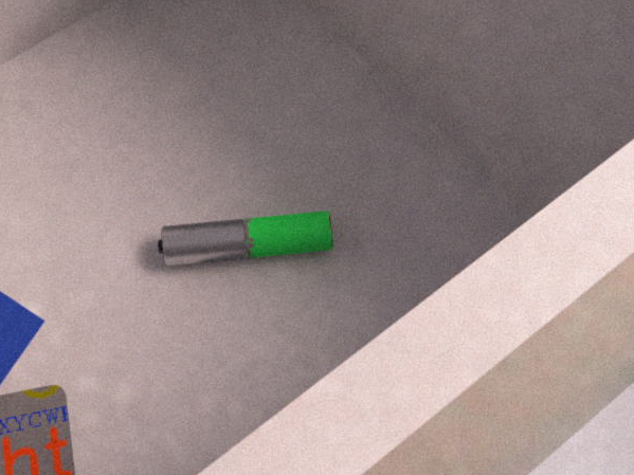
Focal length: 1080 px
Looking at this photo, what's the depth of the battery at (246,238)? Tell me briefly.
Approximately 0.279 metres.
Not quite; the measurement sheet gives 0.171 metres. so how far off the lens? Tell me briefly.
The answer is 0.171 metres.
